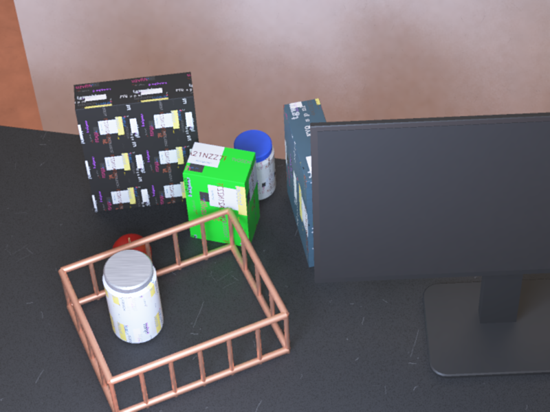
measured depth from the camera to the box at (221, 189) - 8 feet
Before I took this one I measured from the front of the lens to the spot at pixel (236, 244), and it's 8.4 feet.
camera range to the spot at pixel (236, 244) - 8.4 feet
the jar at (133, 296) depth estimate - 7.7 feet
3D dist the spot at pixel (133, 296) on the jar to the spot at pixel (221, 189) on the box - 0.8 feet
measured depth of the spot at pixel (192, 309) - 8.2 feet
